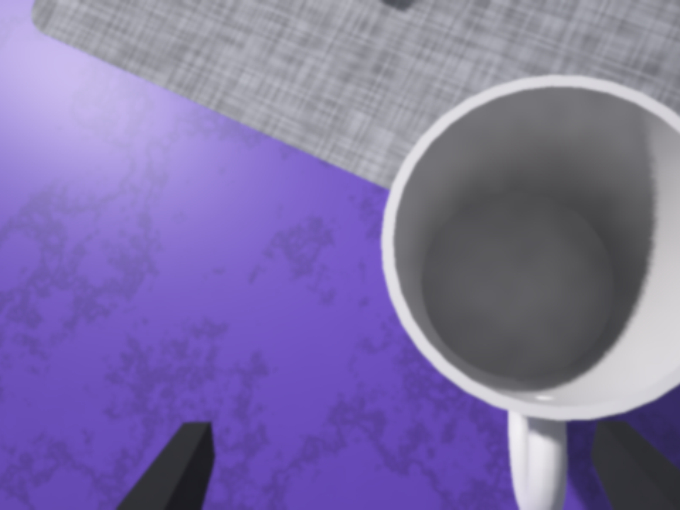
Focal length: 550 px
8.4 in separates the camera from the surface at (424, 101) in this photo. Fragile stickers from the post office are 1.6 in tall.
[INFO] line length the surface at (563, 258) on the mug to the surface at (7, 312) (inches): 8.8
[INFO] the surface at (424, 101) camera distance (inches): 8.4
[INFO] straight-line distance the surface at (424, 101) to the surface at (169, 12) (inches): 4.7
